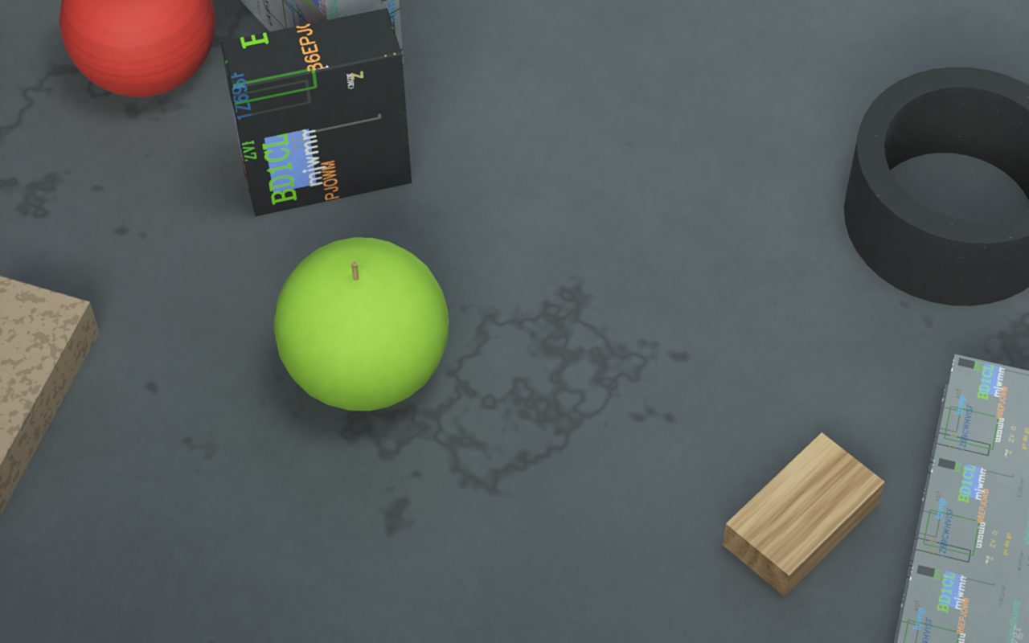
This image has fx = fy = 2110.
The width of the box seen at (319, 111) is 3 inches.
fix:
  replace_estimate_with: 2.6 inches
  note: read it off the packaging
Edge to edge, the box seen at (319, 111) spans 2.6 inches.
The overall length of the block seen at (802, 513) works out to 2.2 inches.
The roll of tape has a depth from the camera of 31.4 inches.
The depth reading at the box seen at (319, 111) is 31.9 inches.
